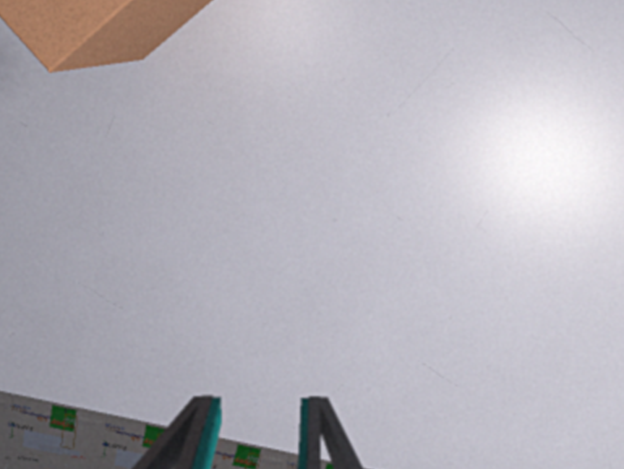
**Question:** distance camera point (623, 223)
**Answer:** 10.6 in

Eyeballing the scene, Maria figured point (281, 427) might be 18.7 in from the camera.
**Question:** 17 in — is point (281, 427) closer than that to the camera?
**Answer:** Yes

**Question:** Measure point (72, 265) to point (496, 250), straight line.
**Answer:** 9.4 in

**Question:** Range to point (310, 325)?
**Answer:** 11.8 in

